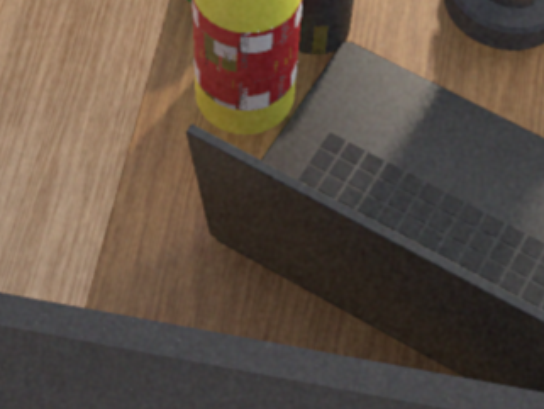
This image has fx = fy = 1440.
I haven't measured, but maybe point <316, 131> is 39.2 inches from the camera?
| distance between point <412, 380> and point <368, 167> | 16.8 inches |
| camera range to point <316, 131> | 49.1 inches |
